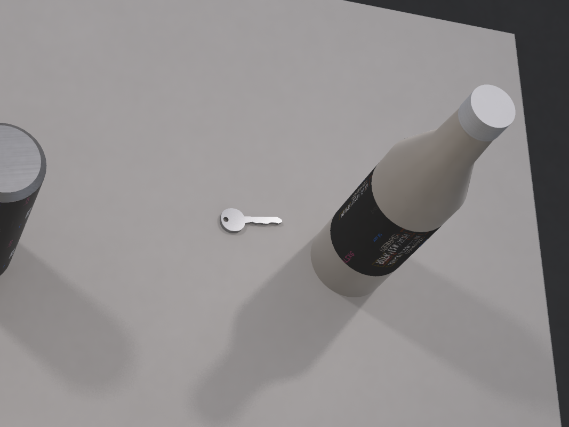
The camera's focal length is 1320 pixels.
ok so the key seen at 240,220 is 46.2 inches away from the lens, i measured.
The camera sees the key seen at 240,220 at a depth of 46.2 inches.
